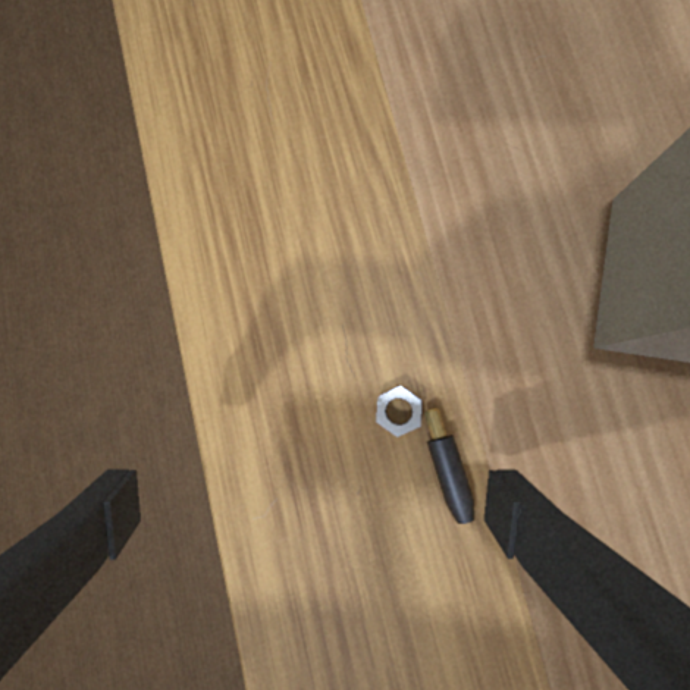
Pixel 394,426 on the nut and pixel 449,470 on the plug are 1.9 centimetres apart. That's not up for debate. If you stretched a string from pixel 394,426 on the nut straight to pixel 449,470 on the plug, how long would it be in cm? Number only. 1.9
